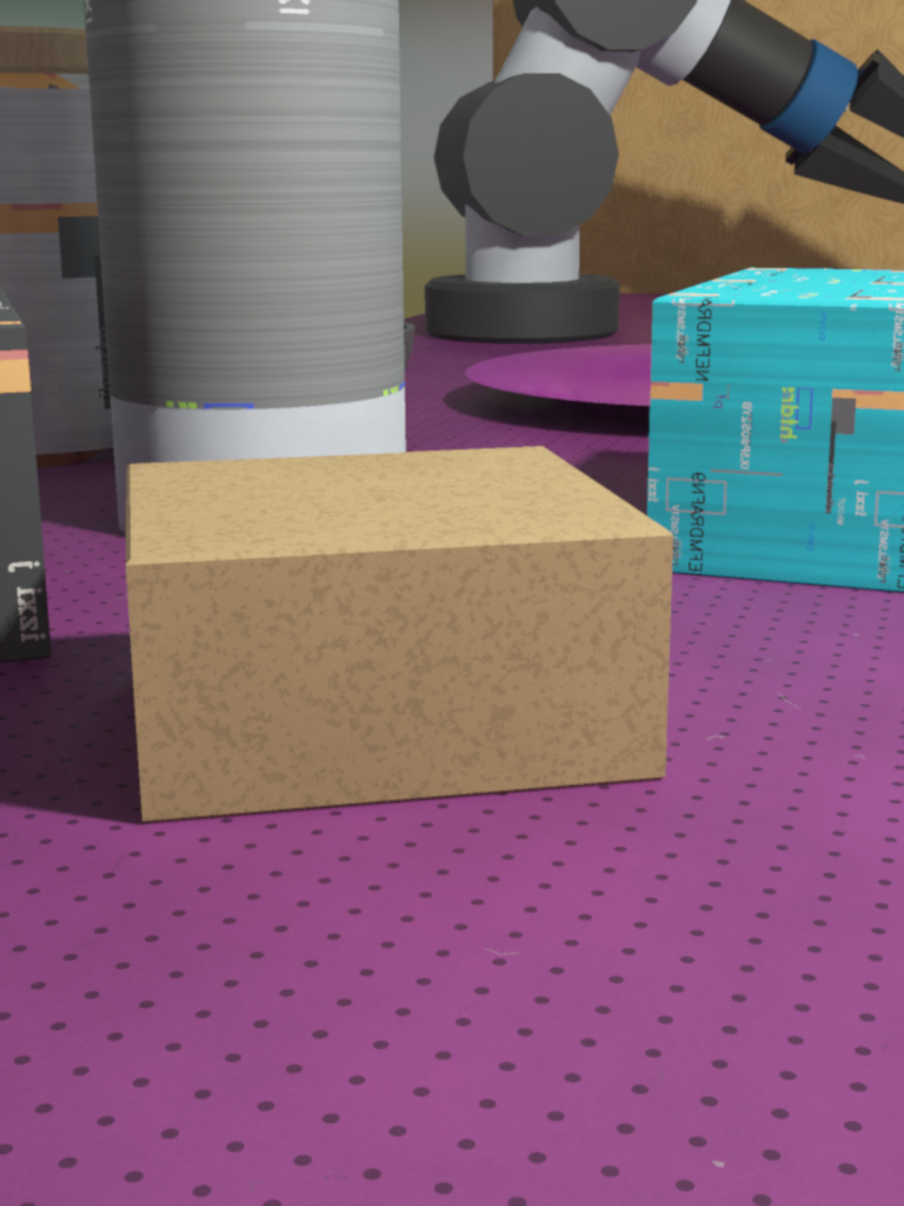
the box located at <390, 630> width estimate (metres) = 0.09
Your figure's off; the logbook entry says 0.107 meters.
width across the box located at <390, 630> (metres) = 0.107
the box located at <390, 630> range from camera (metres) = 0.305
